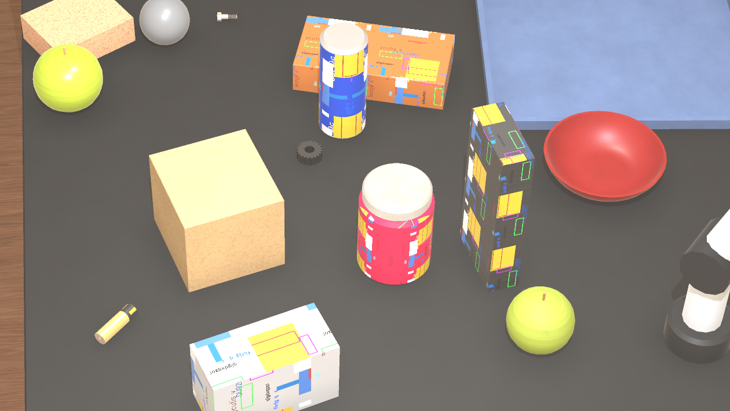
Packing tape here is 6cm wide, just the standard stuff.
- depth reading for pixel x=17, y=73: 339cm
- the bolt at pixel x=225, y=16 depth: 218cm
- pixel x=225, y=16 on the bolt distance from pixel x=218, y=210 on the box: 42cm
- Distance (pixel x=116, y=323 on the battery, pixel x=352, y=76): 38cm
